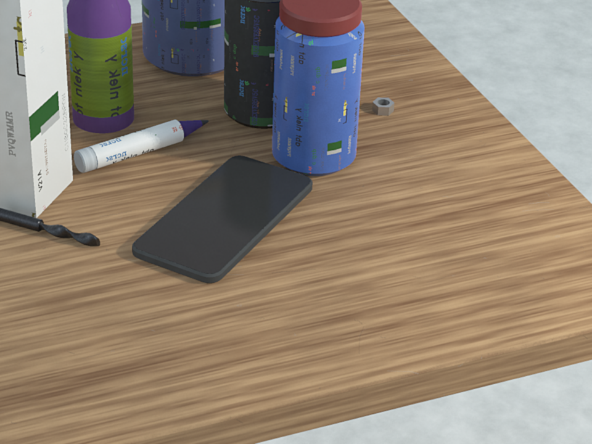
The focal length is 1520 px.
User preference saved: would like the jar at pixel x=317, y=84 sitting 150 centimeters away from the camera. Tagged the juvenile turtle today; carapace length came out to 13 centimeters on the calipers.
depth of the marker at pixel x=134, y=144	121.1 centimeters
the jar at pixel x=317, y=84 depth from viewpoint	115.5 centimeters
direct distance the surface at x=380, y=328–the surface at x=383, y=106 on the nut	29.3 centimeters
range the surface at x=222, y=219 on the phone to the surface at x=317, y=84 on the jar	12.5 centimeters
